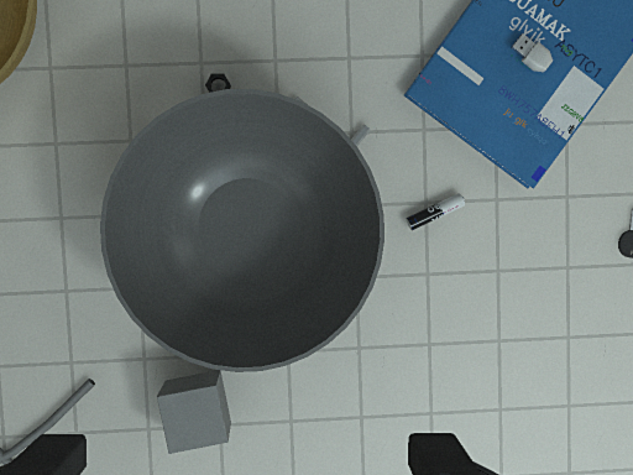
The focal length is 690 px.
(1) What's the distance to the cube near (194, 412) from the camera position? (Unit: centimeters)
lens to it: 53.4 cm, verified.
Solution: 53.4 cm
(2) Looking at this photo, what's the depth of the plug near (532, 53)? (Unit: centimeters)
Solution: 55.8 cm
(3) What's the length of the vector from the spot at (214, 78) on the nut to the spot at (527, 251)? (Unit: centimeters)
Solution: 30.1 cm
